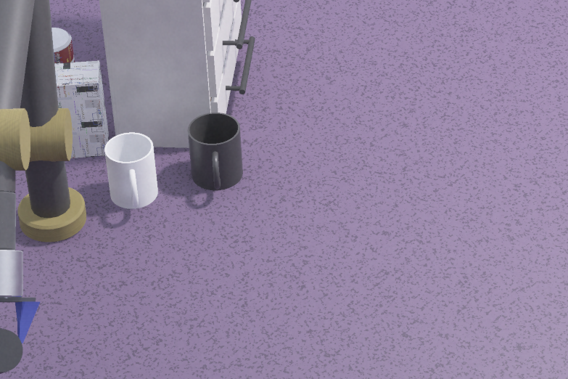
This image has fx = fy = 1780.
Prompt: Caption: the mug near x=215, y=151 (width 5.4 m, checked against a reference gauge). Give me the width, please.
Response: That 5.4 m doesn't fit this picture. I'd estimate 0.09 m.

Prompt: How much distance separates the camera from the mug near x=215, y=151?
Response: about 2.9 m

